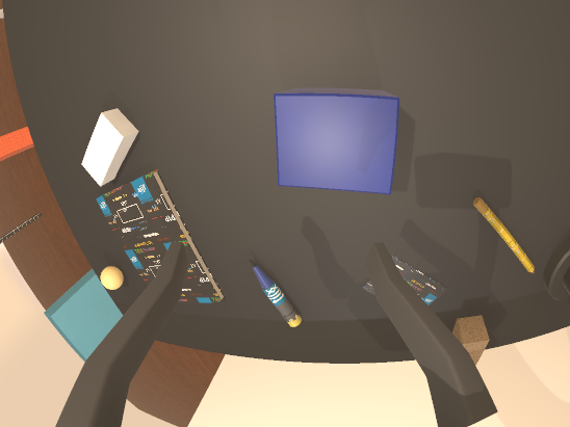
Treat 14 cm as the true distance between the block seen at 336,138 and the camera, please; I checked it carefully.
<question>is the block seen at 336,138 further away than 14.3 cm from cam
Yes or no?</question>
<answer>no</answer>
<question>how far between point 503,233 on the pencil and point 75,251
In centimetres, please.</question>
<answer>232.9 cm</answer>
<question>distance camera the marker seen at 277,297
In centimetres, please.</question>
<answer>29.7 cm</answer>
